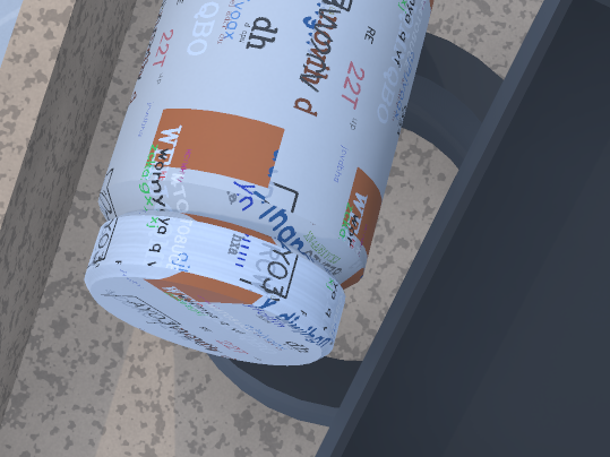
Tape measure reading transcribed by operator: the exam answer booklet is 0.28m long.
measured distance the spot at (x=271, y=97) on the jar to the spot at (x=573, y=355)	0.1m
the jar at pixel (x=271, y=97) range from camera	0.32m
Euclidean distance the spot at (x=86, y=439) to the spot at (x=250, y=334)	0.1m
